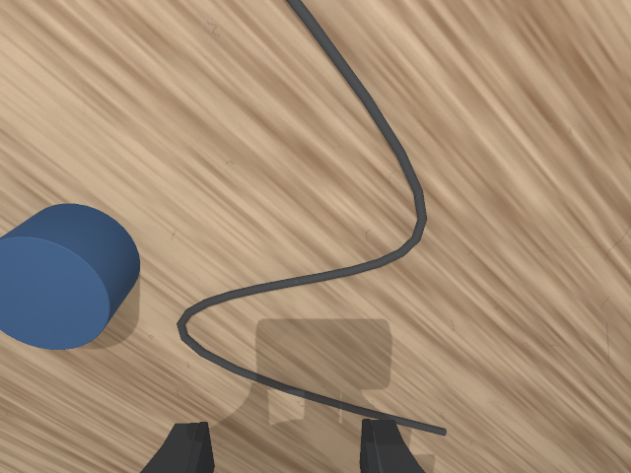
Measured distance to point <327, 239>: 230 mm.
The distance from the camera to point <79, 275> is 192 mm.
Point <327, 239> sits 230 mm from the camera.
